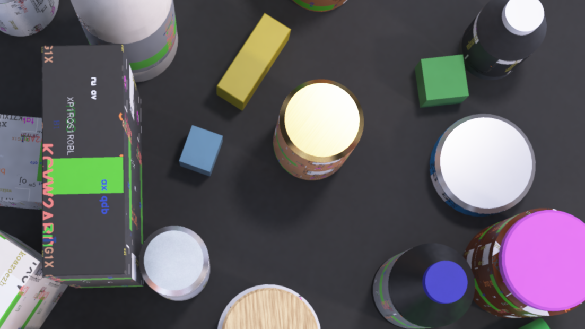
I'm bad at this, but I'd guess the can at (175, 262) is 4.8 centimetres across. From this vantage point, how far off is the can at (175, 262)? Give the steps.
True size ≈ 5.3 cm
Edges: (139, 263), (209, 263)
Apparent size = 209 − 139 = 70 px
Focal length ≈ 1290 px
Depth = focal length × true size ÷ apparent size = 1290 × 5.3 ÷ 70 = 97.7 cm
